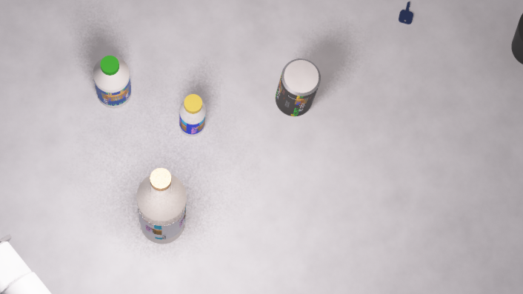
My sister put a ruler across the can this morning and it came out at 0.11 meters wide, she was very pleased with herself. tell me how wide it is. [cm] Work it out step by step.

Real size ≈ 11.0 cm (as stated)
No estimate is needed, so the answer is 11.0 cm.
